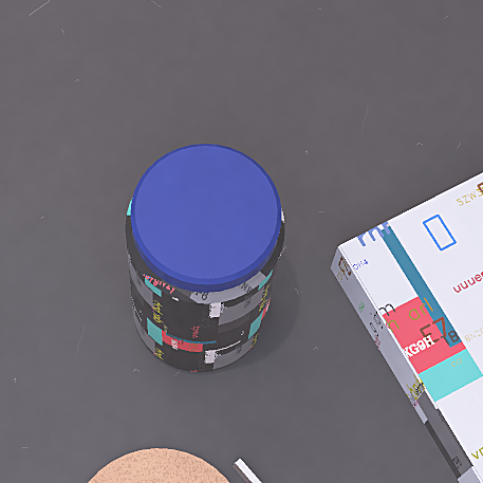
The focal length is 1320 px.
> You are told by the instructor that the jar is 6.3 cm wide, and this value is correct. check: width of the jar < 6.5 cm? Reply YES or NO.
YES
